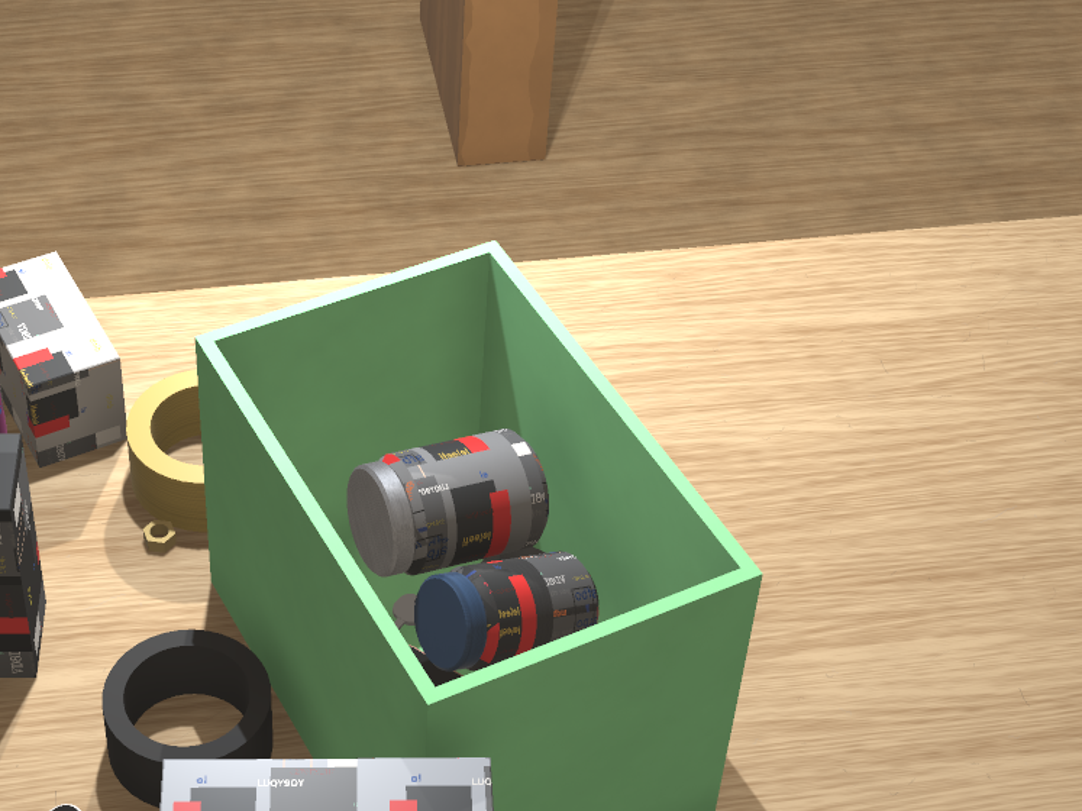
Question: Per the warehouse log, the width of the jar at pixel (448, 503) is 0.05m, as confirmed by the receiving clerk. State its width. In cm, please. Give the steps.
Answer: True span ≈ 5.0 cm, as given
There's nothing to calculate: the width is 5.0 cm.
